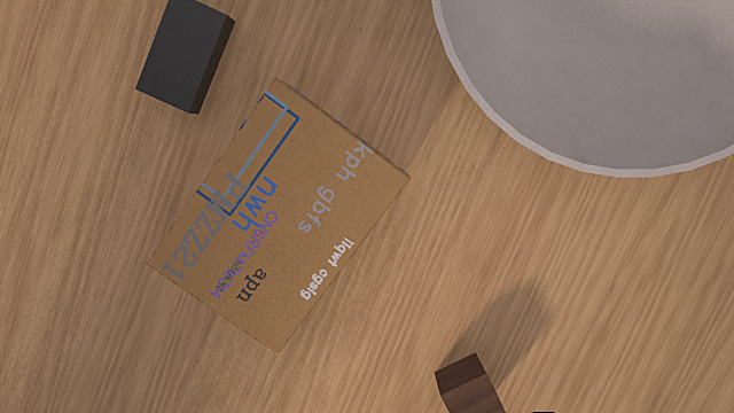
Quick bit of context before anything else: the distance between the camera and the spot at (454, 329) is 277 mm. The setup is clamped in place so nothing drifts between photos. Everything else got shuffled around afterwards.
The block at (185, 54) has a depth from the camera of 243 mm.
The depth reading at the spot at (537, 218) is 268 mm.
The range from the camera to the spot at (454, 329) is 277 mm.
